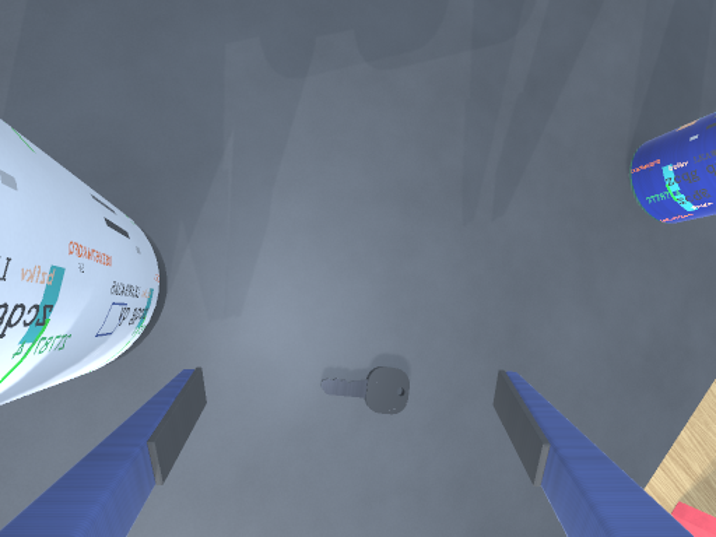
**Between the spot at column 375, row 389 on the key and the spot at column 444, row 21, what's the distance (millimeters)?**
198mm

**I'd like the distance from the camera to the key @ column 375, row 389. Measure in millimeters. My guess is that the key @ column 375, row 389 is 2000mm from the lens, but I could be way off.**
177mm

